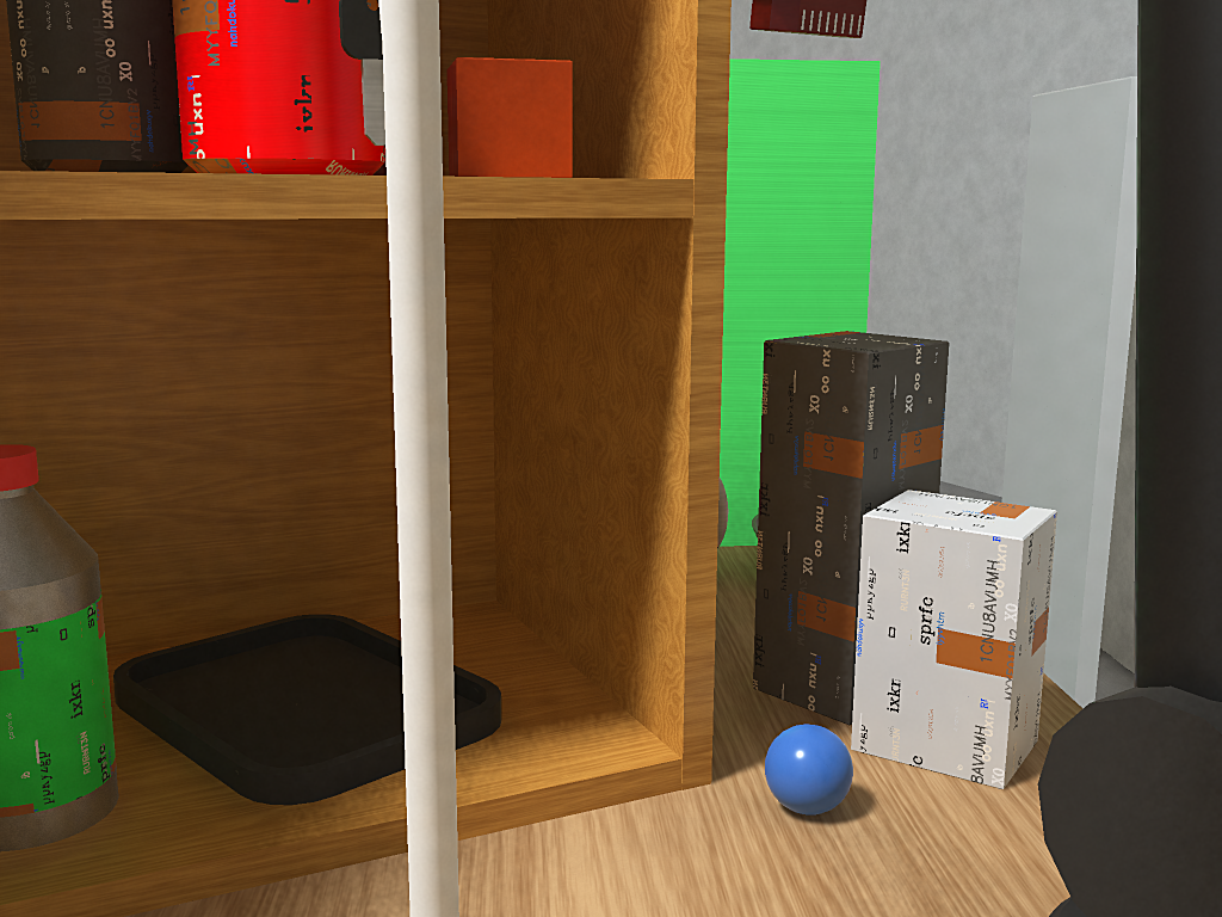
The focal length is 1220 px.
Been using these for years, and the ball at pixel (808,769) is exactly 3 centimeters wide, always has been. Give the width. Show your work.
Physical size: about 3.0 cm (as stated)
So the width is 3.0 cm.
